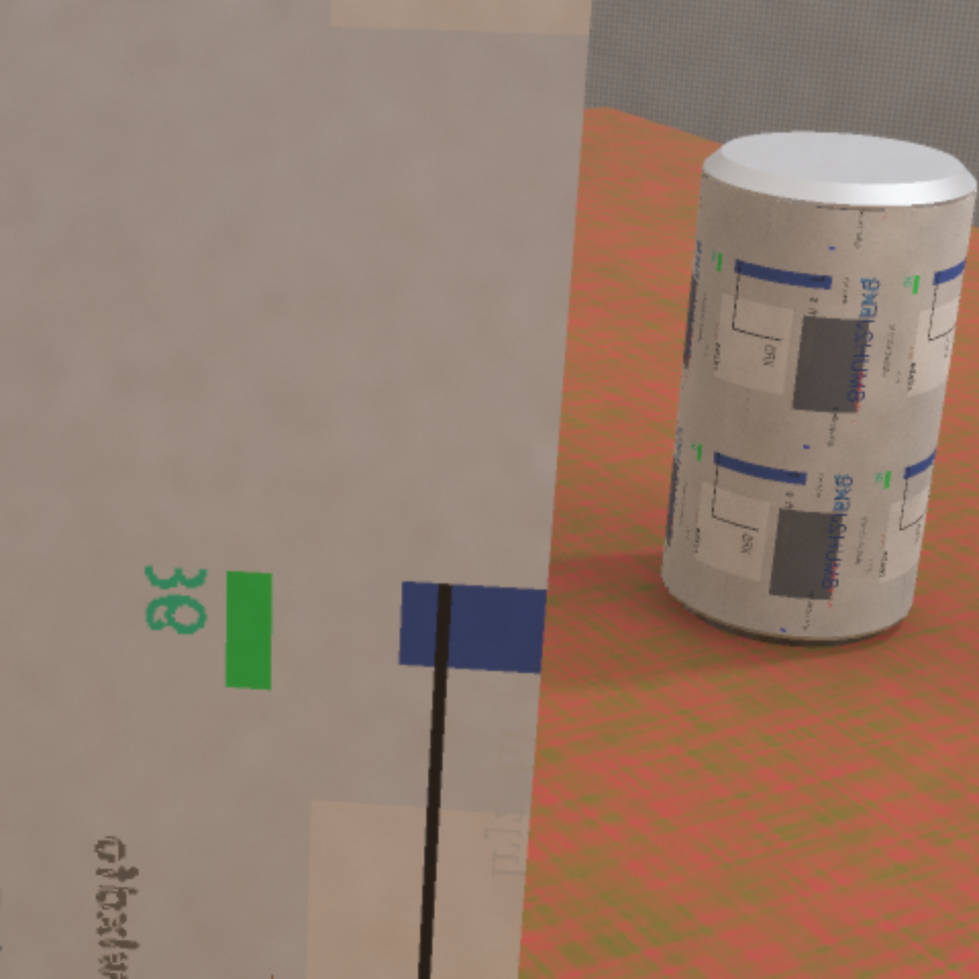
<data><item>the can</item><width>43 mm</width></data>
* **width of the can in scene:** 43 mm
